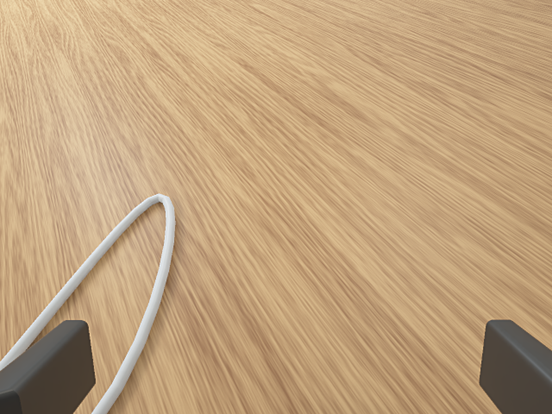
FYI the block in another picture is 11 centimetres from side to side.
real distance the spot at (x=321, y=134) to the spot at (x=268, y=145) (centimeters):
3.8
